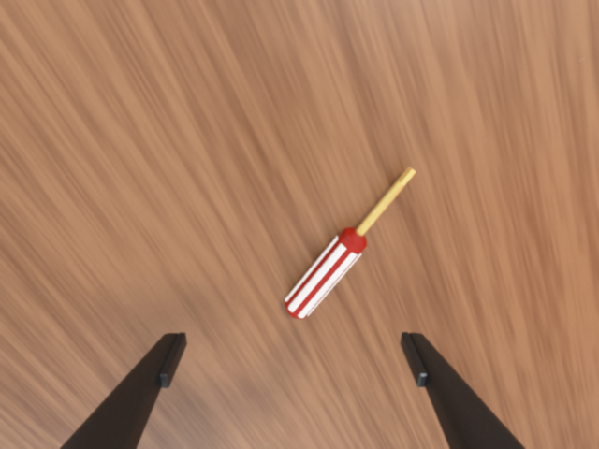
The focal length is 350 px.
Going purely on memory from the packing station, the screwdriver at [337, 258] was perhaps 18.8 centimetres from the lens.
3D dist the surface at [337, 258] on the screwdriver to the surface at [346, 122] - 8.1 centimetres
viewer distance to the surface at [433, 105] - 19.6 centimetres
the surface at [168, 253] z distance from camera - 23.3 centimetres
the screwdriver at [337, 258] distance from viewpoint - 21.4 centimetres
